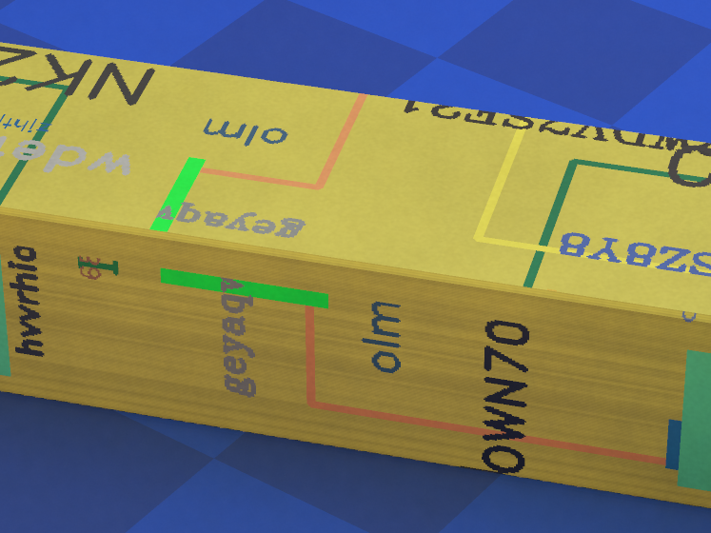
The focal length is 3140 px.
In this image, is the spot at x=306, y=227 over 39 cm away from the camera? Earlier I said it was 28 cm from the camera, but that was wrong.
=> Yes.
